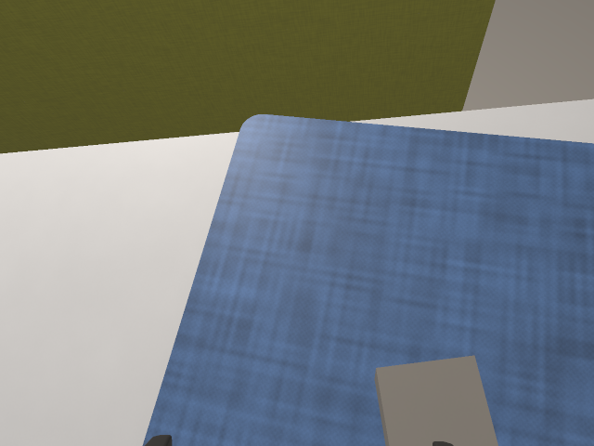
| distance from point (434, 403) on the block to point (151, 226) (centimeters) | 18 |
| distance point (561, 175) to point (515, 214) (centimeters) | 3 |
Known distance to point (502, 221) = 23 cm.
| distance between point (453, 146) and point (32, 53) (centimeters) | 67 |
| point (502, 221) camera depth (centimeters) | 23 |
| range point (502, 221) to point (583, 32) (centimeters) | 141 |
